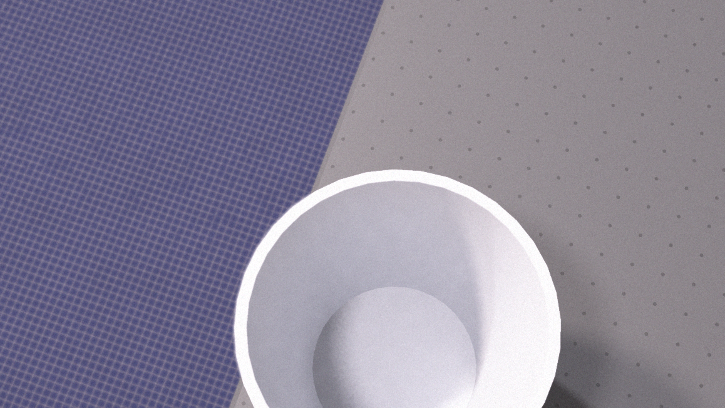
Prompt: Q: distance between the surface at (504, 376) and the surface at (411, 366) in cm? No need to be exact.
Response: Approx. 4 cm.

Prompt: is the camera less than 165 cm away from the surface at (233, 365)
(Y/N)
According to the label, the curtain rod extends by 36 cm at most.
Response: Y.

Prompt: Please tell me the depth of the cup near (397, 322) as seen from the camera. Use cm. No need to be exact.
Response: Approx. 35 cm.

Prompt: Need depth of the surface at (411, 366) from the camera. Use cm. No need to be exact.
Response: Approx. 34 cm.

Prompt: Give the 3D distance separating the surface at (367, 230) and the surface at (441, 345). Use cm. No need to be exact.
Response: Approx. 6 cm.

